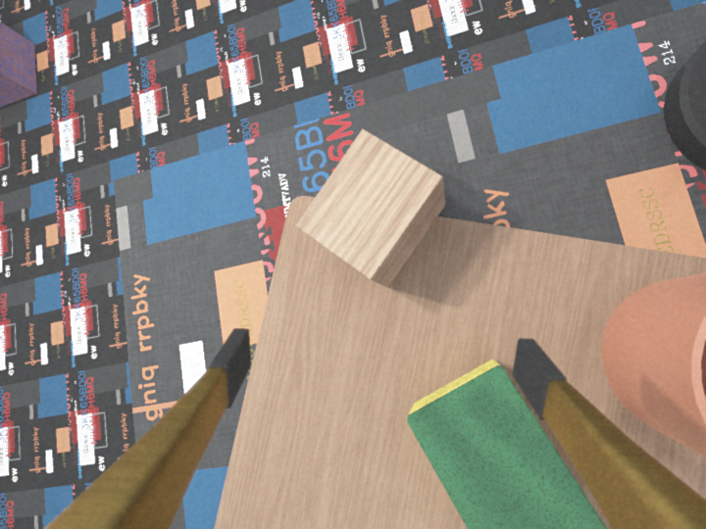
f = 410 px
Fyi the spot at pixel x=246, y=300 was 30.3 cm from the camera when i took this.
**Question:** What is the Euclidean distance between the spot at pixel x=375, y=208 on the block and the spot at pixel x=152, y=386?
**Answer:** 22.3 cm.

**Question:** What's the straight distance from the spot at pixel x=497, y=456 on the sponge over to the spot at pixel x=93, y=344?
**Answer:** 113.8 cm.

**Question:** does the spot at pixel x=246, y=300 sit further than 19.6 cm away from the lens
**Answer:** Yes.

